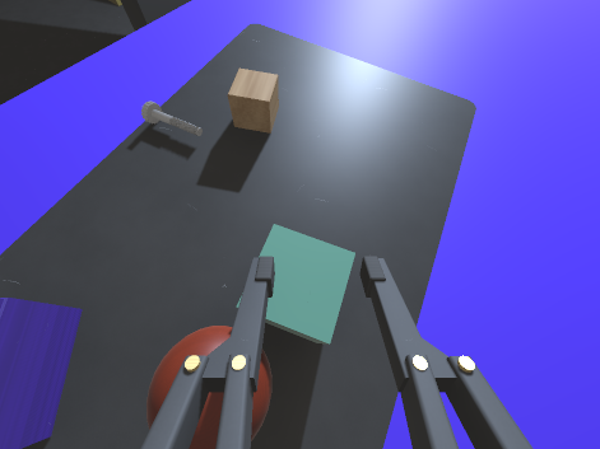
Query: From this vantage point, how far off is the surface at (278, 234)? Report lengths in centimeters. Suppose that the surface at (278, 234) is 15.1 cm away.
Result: 15.1 cm.
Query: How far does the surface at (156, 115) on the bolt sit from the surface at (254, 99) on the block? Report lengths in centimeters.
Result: 9.7 cm.
